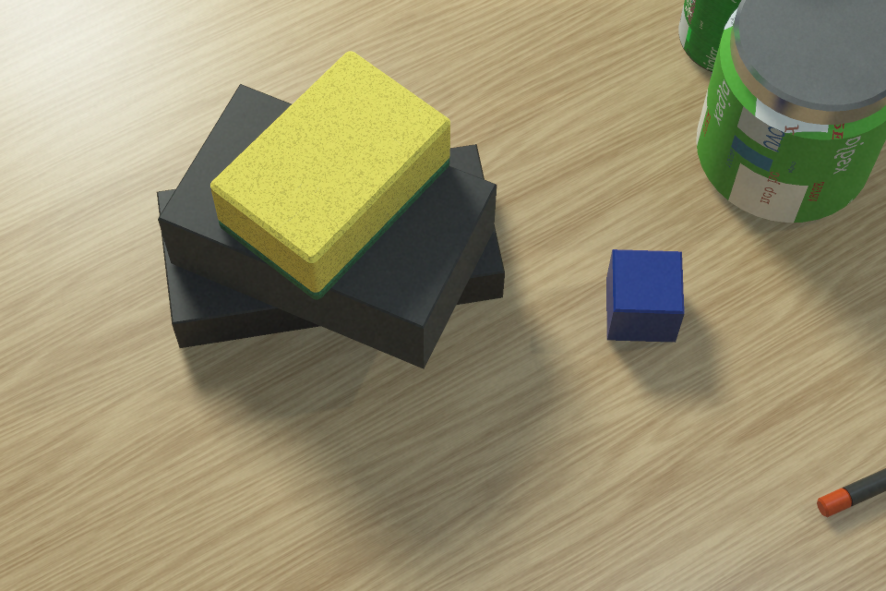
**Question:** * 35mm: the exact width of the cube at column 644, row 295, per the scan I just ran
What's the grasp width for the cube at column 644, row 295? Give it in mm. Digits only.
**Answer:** 35

